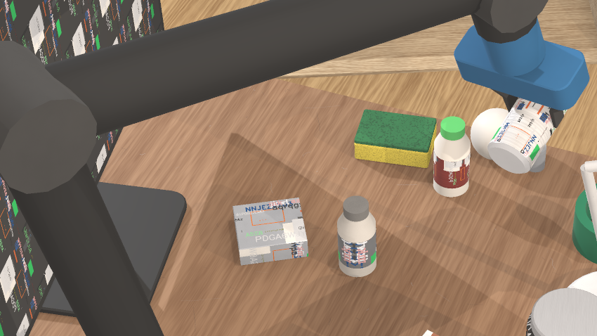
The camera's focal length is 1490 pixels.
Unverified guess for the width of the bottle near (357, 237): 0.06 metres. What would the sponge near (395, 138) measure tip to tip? Around 0.1 metres, longest side.
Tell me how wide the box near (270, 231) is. Approximately 0.08 metres.
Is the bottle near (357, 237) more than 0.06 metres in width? No
